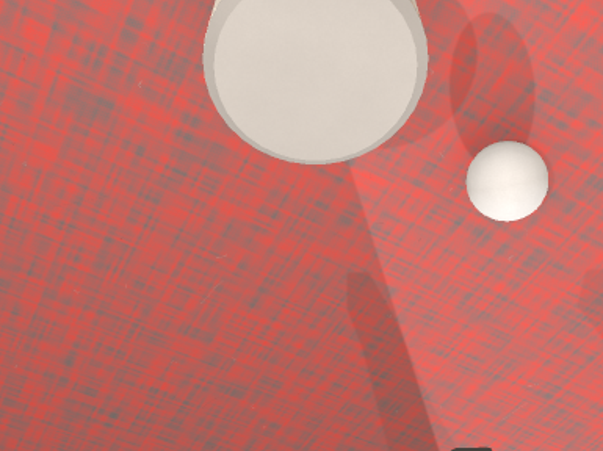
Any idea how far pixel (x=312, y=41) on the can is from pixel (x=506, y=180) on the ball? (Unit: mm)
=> roughly 154 millimeters
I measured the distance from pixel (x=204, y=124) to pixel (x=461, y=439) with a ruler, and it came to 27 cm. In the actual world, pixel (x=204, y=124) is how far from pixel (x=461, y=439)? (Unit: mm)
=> 270 millimeters
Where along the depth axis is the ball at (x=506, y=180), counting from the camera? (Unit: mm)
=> roughly 328 millimeters
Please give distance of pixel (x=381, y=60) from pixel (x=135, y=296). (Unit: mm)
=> roughly 238 millimeters
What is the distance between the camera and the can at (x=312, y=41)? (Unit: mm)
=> roughly 221 millimeters
